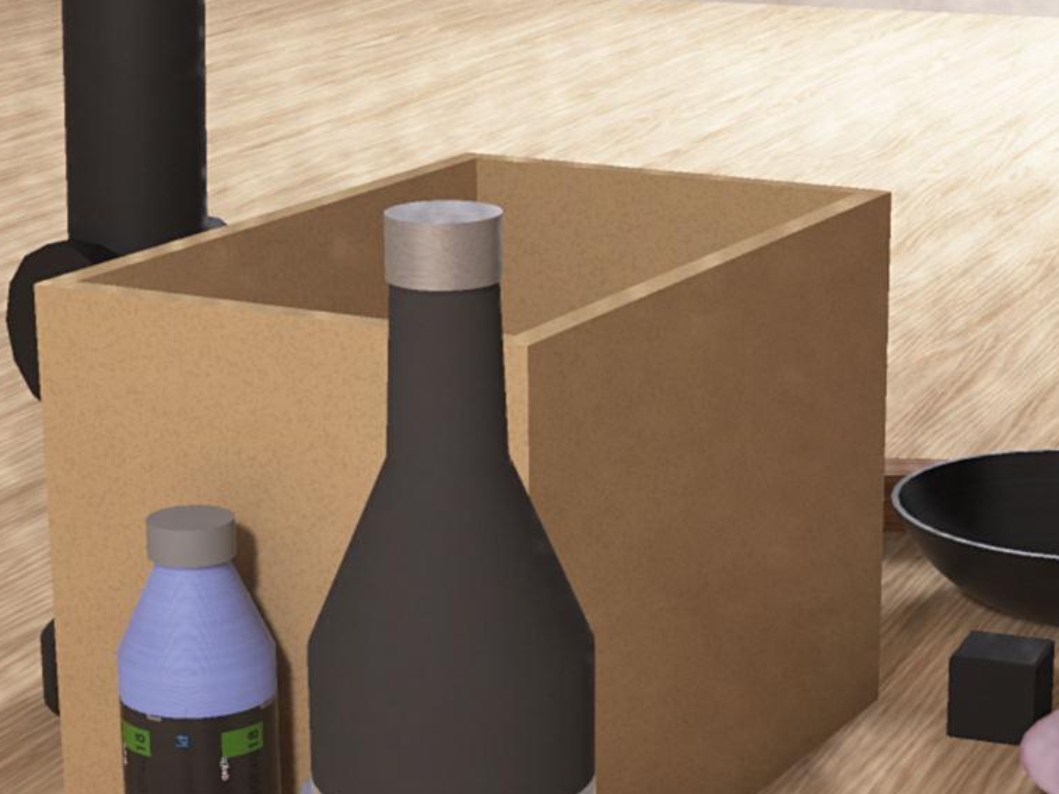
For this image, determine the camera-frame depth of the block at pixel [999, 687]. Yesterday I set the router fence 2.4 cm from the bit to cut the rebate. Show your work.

True size ≈ 4.5 cm
Edges: (949, 682), (1053, 694)
Size in the image = √((1053 − 949)² + (694 − 682)²) = 105 px
Focal length ≈ 2970 px
Distance = focal length × true size / size in the image = 2970 × 4.5 / 105 = 127.3 cm
